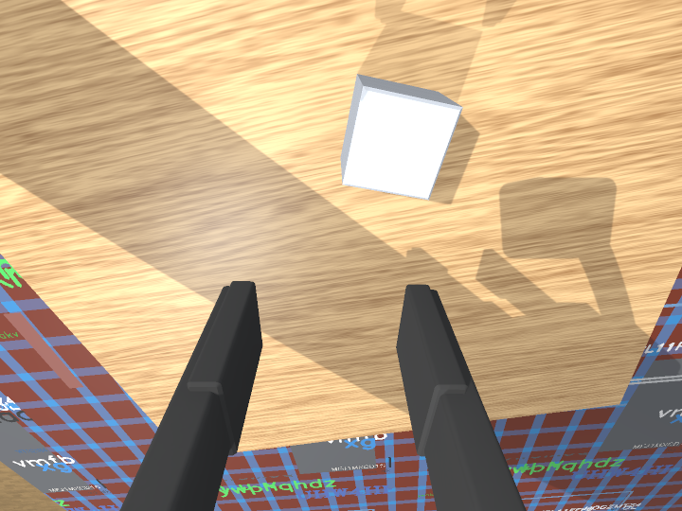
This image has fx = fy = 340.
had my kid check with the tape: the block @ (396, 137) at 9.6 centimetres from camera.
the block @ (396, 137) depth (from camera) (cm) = 9.6
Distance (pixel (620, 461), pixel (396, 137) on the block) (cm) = 32.5
